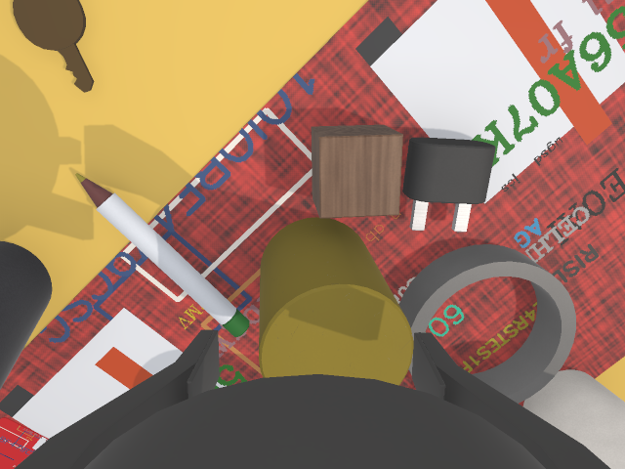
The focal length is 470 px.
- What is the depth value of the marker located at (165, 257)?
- Approximately 9 inches
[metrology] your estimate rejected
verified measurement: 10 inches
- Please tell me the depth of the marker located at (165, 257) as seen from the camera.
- 10 inches
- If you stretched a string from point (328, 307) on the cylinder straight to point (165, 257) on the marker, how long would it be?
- Approximately 4 inches
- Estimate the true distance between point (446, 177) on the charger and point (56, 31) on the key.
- Approximately 8 inches
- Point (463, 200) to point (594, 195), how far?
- Approximately 4 inches
